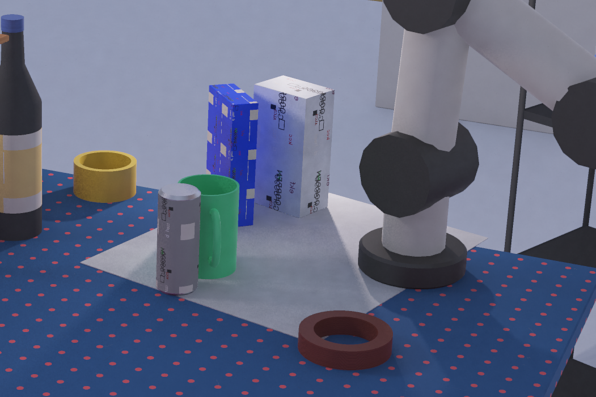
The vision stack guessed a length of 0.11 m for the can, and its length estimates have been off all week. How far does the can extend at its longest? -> 0.14 m.
